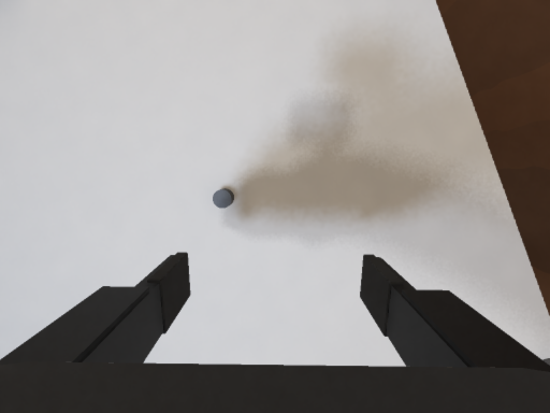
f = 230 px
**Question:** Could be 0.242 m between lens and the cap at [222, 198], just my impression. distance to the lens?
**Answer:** 0.214 m

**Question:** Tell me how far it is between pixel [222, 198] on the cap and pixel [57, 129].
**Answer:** 0.173 m

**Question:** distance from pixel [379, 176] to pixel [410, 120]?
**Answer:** 0.057 m

